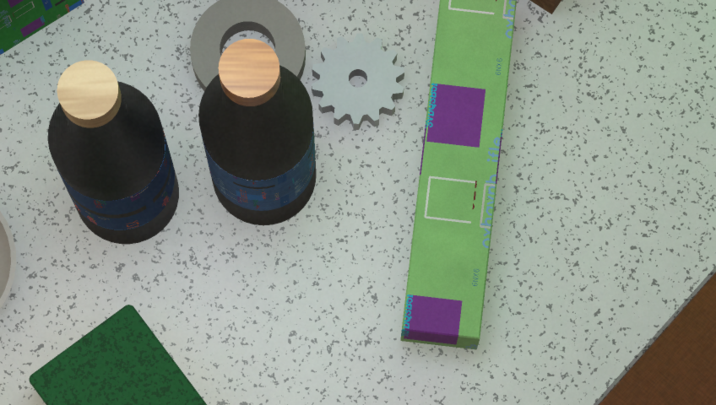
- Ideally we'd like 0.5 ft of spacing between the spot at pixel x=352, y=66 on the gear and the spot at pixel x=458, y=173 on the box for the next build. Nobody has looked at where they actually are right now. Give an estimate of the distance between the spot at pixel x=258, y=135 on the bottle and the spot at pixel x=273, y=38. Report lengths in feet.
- 0.6 ft.
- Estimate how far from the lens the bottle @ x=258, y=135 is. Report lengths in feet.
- 4.4 ft.
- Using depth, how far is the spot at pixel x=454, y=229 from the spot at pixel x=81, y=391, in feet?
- 0.7 ft.
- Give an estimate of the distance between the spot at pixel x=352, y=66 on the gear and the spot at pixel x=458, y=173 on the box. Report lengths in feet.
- 0.3 ft.
